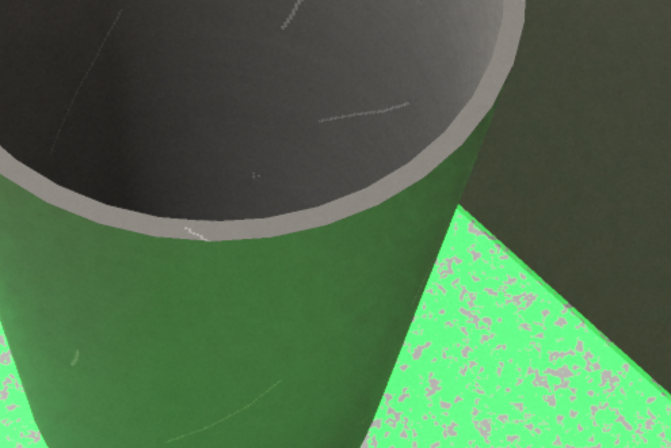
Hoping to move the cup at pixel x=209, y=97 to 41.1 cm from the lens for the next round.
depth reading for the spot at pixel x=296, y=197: 48.8 cm
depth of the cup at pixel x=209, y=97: 47.5 cm
